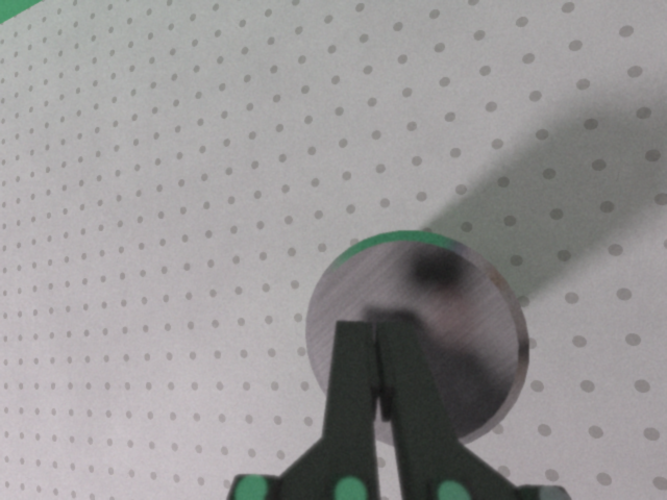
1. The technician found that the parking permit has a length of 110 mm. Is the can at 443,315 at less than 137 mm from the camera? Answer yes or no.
yes
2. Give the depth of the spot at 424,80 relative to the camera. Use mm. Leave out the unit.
211
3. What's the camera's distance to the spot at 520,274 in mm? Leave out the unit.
187
